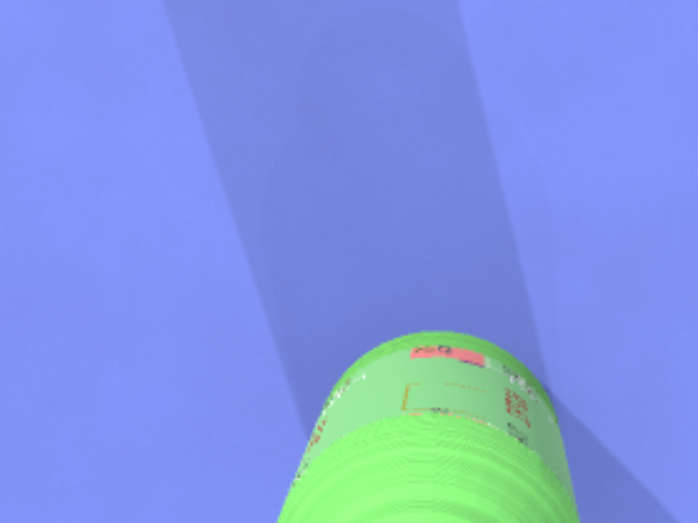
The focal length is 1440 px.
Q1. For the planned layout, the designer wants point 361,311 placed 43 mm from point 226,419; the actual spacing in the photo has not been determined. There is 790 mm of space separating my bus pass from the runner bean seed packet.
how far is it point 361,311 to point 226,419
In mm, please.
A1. Approximately 38 mm.

